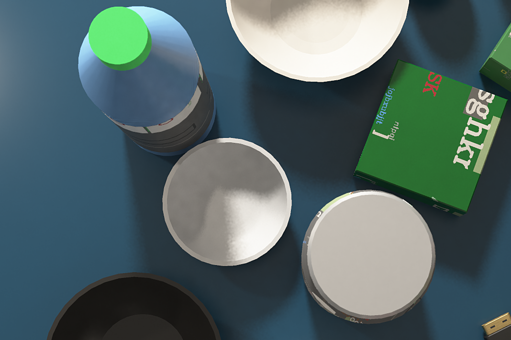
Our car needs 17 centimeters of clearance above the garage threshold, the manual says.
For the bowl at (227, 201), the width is 9 centimeters.
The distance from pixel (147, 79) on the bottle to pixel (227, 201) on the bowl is 16 centimeters.
